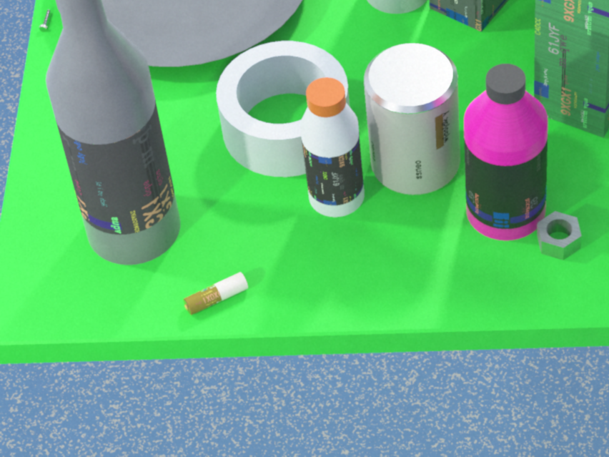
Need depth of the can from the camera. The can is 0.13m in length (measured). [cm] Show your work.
True size = 13.0 cm, as given
Endpoints: (409, 43), (414, 194)
Size in pixels = √((414 - 409)² + (194 - 43)²) = 151 px
Focal length ≈ 1960 px
Depth = focal length · true size / size in pixels = 1960 · 13.0 / 151 = 168.7 cm
